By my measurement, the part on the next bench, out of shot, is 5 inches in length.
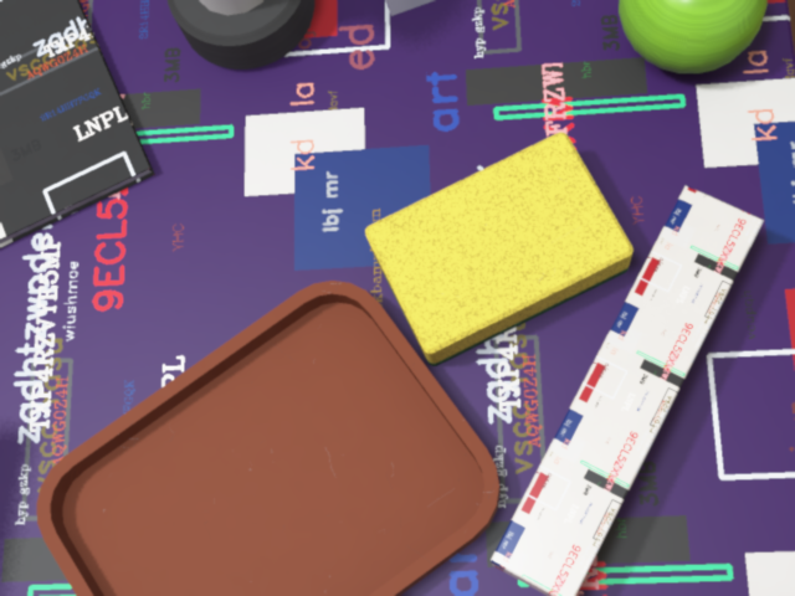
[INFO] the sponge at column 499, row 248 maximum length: 4.4 inches
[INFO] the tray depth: 23 inches
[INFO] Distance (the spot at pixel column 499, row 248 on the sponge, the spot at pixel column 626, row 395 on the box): 3.7 inches
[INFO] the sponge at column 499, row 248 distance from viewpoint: 22.6 inches
